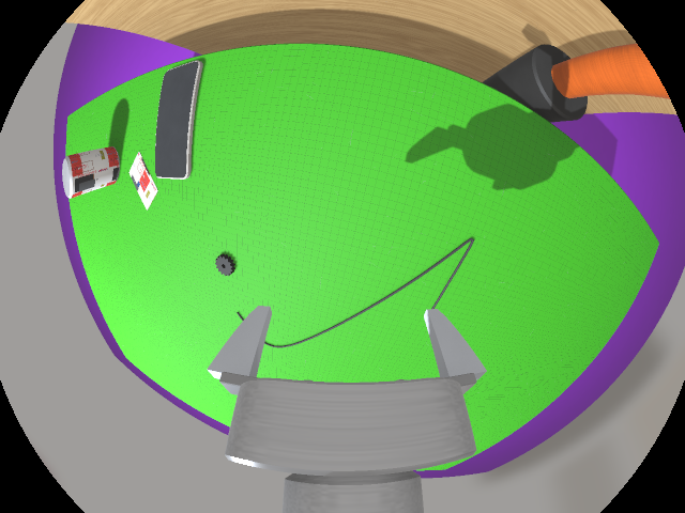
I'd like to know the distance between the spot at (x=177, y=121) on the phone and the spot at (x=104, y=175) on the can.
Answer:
204 mm.
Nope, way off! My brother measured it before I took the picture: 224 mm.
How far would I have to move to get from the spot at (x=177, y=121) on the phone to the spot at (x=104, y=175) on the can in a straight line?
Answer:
224 mm.
